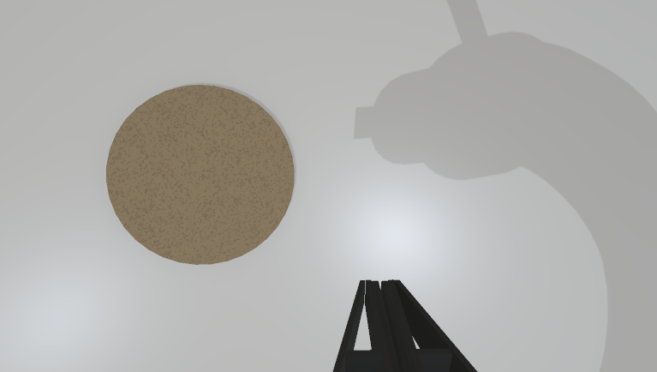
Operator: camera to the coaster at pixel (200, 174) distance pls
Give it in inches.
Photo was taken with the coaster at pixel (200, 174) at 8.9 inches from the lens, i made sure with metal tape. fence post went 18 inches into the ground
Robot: 8.9 inches
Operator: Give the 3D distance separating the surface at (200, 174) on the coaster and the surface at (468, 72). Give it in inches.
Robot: About 7.3 inches
